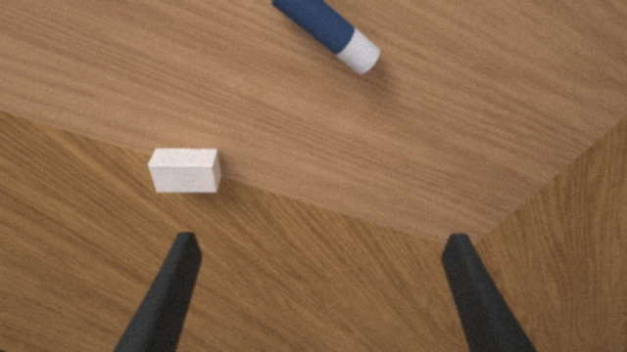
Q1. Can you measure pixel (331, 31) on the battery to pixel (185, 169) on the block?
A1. My estimate is 13.2 centimetres.

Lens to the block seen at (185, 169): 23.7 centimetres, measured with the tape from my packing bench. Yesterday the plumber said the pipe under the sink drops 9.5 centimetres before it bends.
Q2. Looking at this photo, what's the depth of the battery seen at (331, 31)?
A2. The depth is 18.6 centimetres.

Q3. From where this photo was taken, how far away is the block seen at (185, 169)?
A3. 23.7 centimetres.

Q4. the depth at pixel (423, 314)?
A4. That's 43.9 centimetres.

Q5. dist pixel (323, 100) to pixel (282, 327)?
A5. It comes to 32.3 centimetres.

